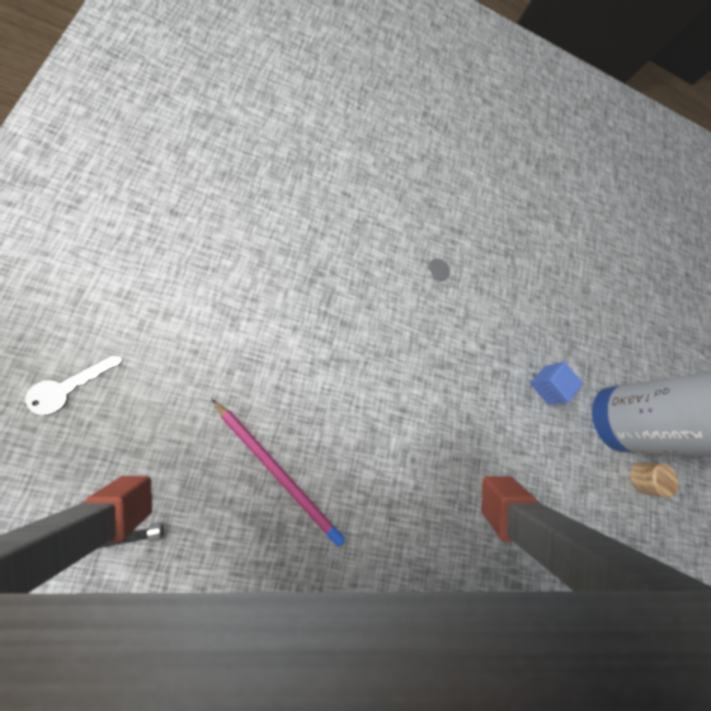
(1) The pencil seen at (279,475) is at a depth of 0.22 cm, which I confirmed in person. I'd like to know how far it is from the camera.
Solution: I think there's been a mix-up: it looks like 0.22 m, not 0.22 cm.
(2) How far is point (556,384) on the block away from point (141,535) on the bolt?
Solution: 0.294 m
